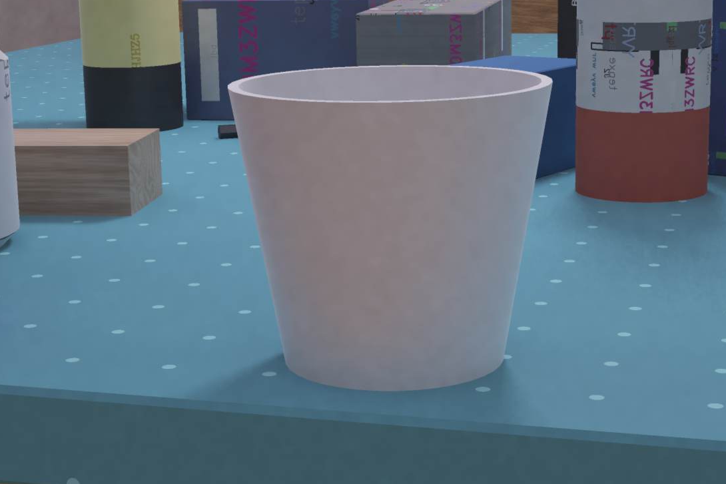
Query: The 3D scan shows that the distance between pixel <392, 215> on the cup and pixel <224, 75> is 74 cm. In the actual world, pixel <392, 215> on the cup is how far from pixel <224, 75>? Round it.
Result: 74 cm
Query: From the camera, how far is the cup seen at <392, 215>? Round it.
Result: 51 cm
